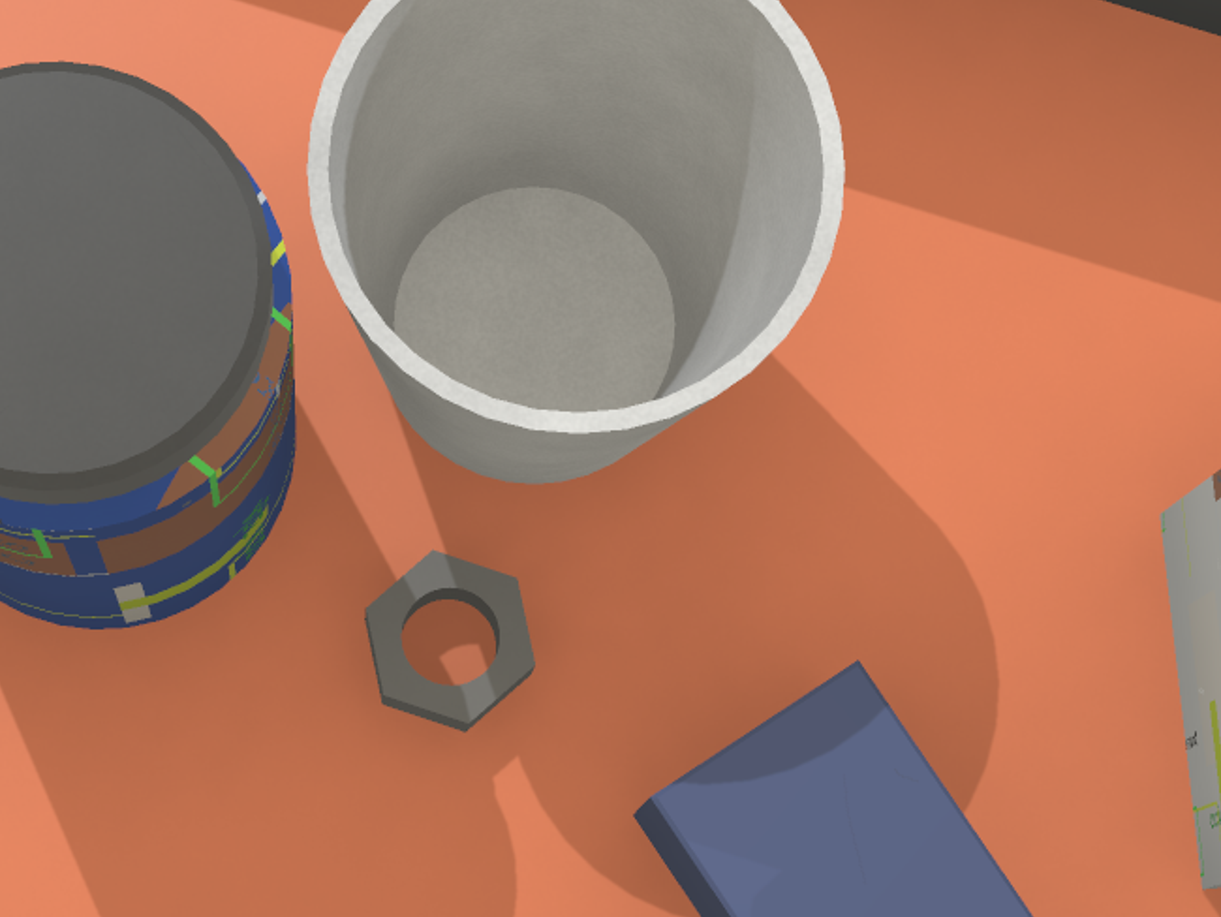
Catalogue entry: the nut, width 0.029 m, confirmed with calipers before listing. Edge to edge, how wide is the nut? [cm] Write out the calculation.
True size ≈ 2.9 cm (your figure)
There's nothing to calculate: the width is 2.9 cm.
